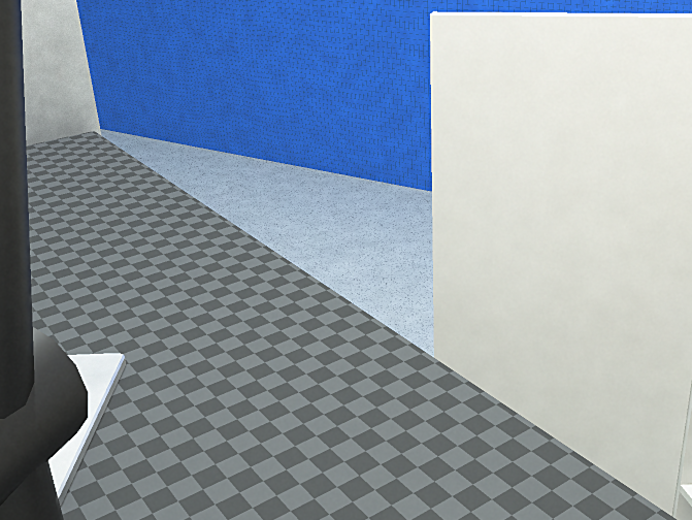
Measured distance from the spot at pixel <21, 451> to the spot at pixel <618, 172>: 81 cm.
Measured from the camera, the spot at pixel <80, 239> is 113 cm away.
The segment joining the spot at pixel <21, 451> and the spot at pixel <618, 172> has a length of 81 cm.
